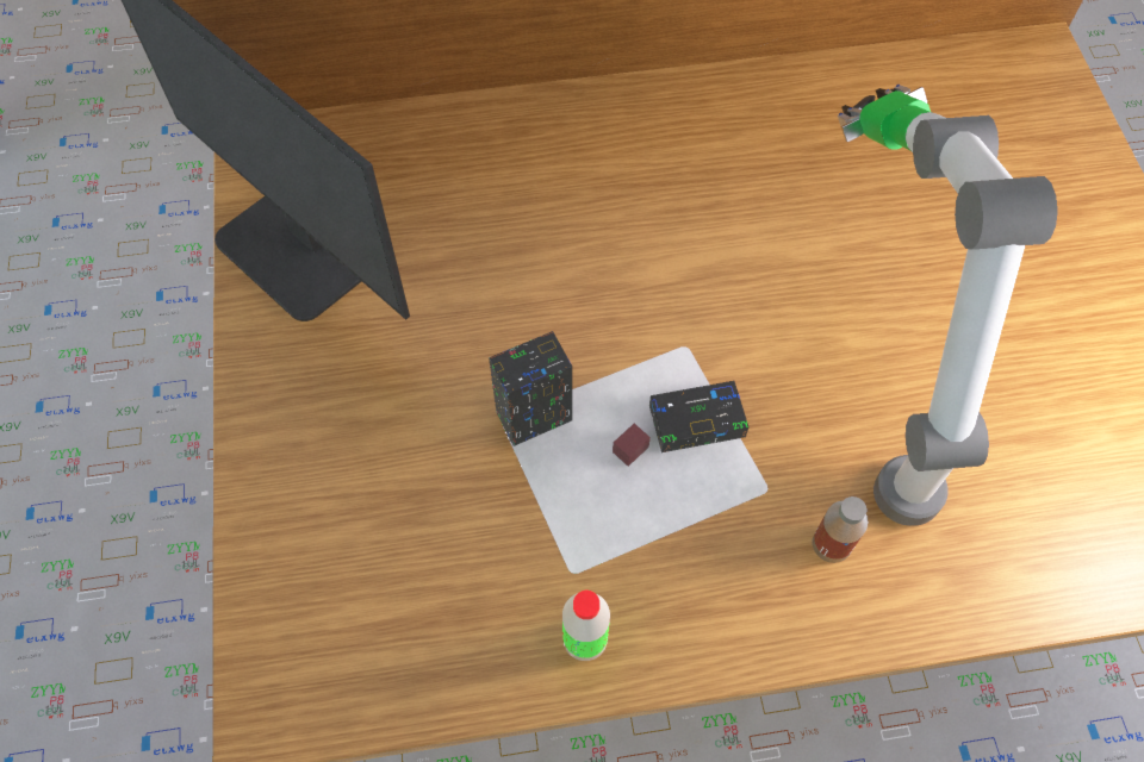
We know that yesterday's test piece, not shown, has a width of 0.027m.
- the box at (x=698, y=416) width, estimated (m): 0.08
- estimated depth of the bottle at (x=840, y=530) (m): 1.29
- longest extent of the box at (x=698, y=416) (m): 0.12
